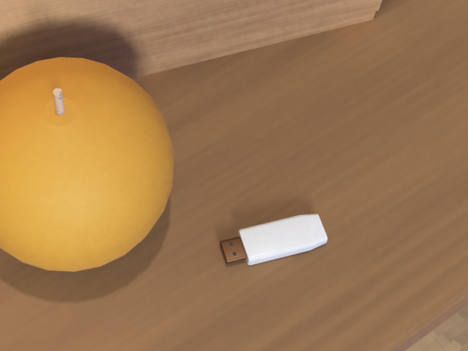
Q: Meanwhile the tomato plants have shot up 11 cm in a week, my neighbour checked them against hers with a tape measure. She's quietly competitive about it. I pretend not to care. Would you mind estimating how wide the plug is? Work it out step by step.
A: Distance ≈ 29.6 cm
Edges: (268, 222), (277, 257)
Span in pixels = √((277 − 268)² + (257 − 222)²) = 36 px
Focal length ≈ 890 px
Physical span = distance × span in pixels / focal length = 29.6 × 36 / 890 = 1.2 cm
